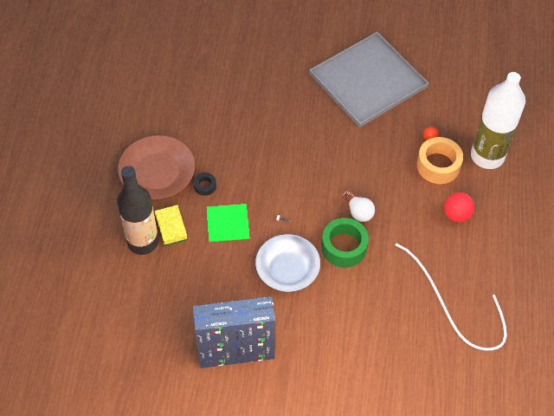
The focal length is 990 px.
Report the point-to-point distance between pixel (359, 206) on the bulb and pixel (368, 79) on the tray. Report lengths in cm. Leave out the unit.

44

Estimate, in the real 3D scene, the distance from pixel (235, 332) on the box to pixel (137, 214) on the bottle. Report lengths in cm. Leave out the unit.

36

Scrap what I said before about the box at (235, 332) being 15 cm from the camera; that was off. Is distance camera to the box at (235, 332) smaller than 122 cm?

No

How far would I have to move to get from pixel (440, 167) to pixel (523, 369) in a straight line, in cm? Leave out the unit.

54

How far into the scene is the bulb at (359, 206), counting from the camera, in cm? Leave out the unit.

238

